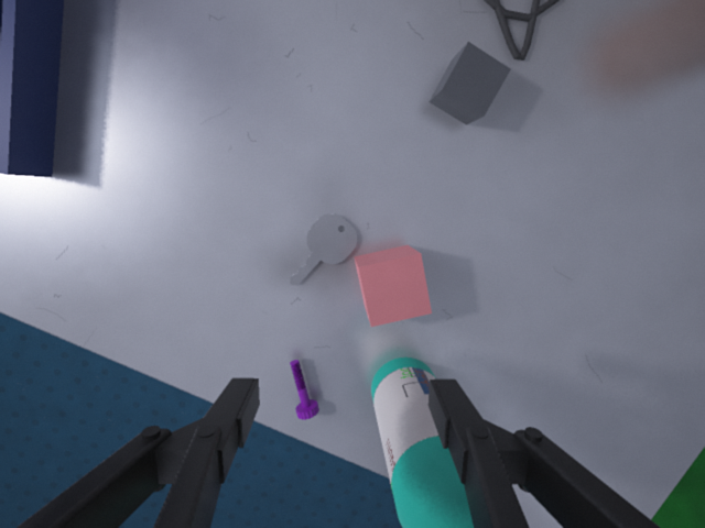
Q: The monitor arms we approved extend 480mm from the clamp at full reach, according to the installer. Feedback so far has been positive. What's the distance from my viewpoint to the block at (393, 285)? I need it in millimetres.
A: around 200mm
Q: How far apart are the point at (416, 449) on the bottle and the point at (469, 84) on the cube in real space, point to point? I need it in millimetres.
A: around 176mm
